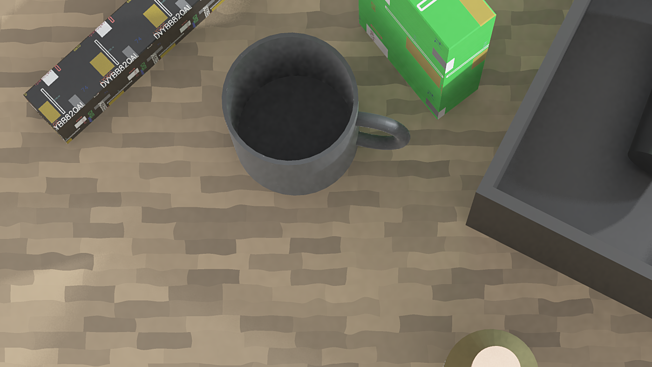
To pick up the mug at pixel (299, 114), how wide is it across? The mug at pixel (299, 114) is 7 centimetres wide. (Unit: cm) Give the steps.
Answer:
Physical size ~ 7.0 cm (given)
Answer: 7.0 cm
